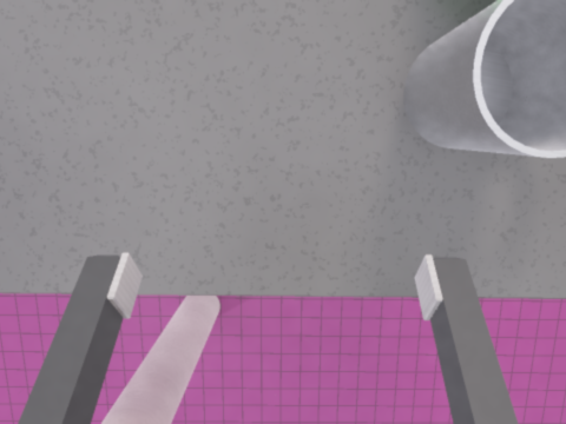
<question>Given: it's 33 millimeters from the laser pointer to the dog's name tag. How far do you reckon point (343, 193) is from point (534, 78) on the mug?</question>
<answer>141 millimeters</answer>
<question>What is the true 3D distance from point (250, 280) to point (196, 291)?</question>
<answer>43 millimeters</answer>
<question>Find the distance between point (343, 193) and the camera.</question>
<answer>283 millimeters</answer>
